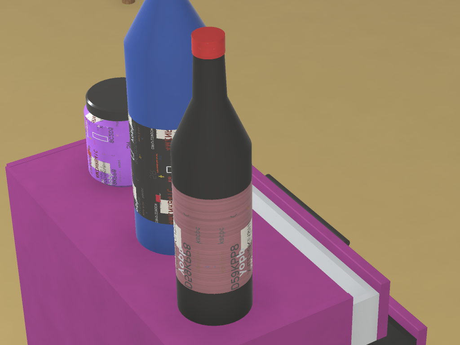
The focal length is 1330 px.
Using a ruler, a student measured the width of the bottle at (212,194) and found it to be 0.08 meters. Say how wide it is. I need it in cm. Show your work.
Physical size = 8.0 cm (given)
So the width is 8.0 cm.
